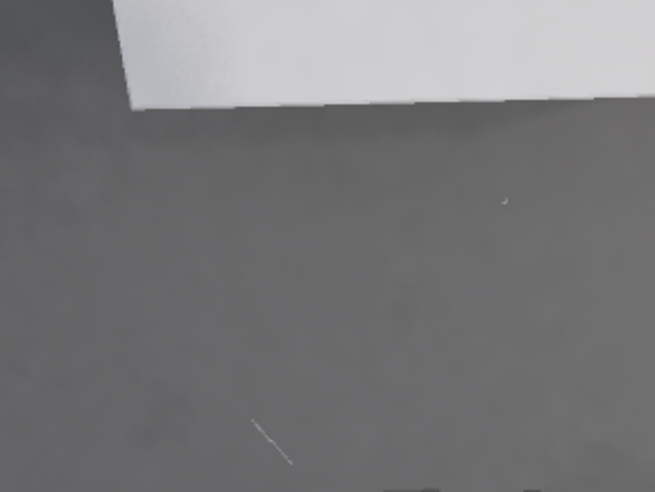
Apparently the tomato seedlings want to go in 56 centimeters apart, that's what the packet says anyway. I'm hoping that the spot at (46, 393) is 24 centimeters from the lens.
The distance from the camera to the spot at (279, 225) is 22.6 centimeters.
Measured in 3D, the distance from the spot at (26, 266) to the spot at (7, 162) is 3.1 centimeters.
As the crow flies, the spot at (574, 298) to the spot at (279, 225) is 8.9 centimeters.
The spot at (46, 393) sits 25.6 centimeters from the camera.
